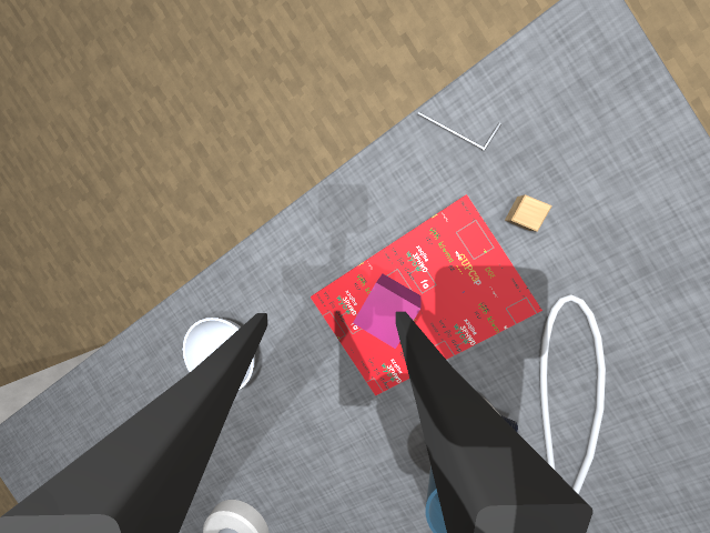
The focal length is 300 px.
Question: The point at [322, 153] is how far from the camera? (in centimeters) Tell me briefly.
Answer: 120.5cm, roughly.

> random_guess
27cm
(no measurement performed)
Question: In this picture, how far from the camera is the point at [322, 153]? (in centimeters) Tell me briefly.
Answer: Maybe 120.5cm.

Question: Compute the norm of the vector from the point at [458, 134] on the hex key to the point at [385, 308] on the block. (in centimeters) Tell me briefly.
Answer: Roughly 17.8cm.

